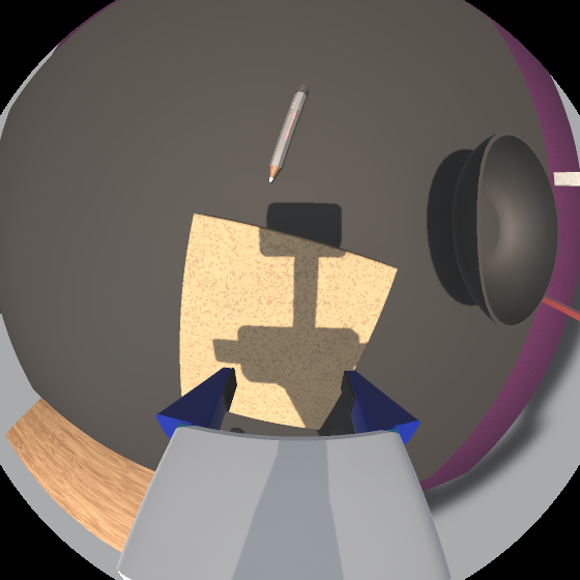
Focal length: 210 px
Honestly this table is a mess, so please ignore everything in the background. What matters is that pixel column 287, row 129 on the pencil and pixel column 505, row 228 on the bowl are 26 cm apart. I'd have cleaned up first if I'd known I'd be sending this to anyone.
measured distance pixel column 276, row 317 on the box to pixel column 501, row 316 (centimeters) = 21
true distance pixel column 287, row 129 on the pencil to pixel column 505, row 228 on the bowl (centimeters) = 26
